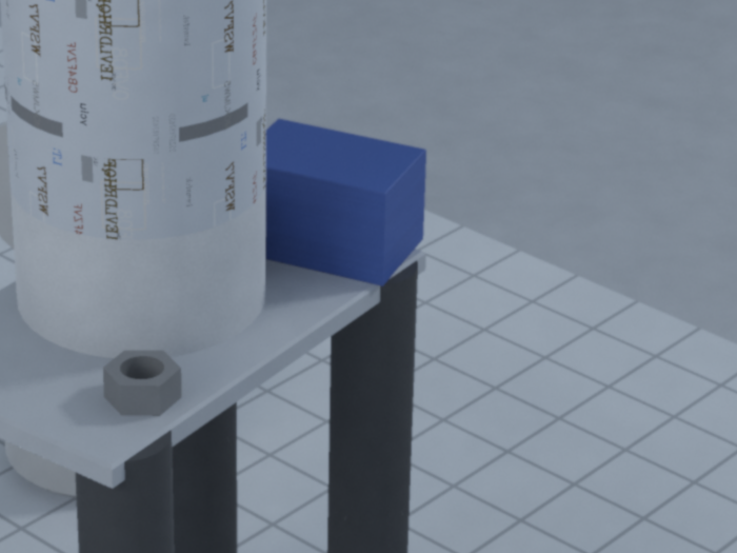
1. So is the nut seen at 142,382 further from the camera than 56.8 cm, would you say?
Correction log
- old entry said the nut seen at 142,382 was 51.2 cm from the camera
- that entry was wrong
Yes.
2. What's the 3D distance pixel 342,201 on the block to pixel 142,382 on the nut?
9.9 cm.
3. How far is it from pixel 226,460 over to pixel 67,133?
19.8 cm.
